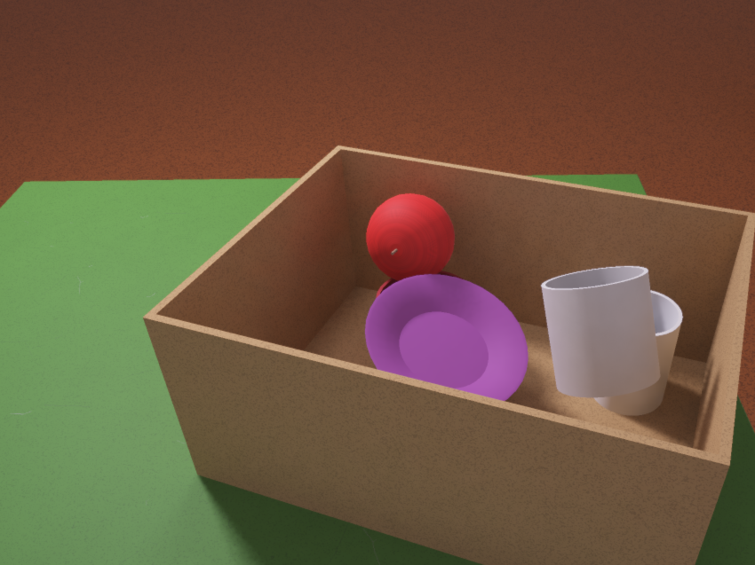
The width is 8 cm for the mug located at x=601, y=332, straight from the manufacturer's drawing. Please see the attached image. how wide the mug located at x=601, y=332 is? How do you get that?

Actual size: about 8.0 cm (from the question)
So the width is 8.0 cm.
